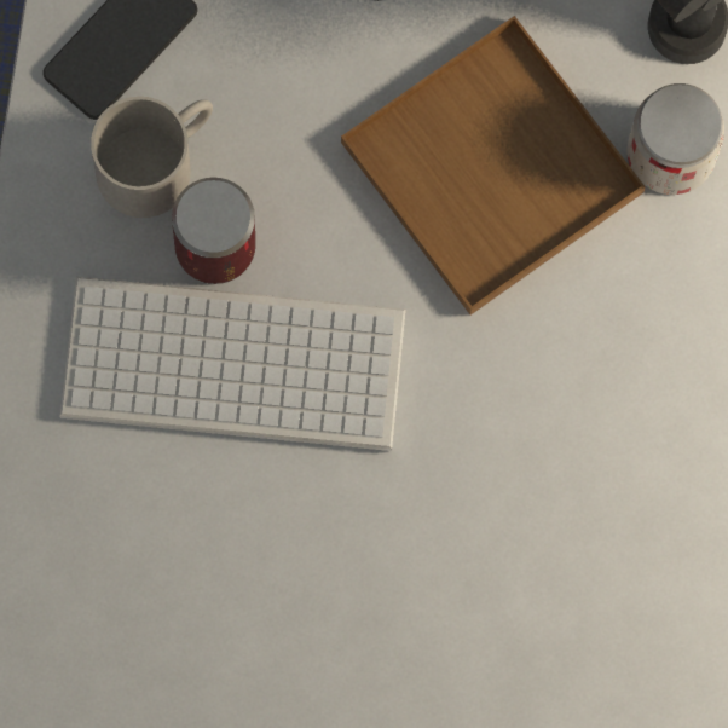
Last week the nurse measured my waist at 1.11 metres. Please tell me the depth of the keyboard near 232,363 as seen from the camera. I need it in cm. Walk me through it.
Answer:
Physical size ≈ 30.0 cm
Edges: (68, 347), (397, 380)
Apparent size = √((397 - 68)² + (380 - 347)²) = 331 px
Focal length ≈ 4520 px
Depth = focal length × physical size / apparent size = 4520 × 30.0 / 331 = 409.7 cm
